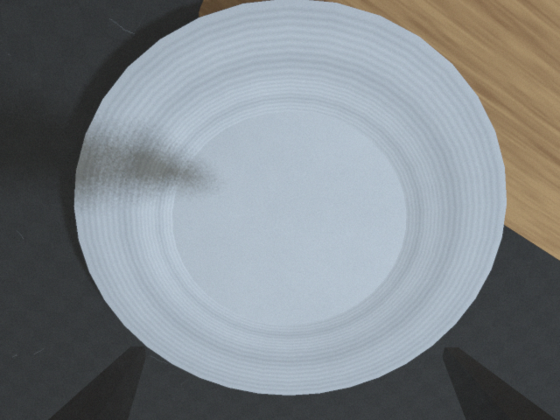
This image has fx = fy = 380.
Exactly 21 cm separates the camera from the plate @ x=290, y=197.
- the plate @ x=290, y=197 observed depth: 21 cm
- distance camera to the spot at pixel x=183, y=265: 22.7 cm
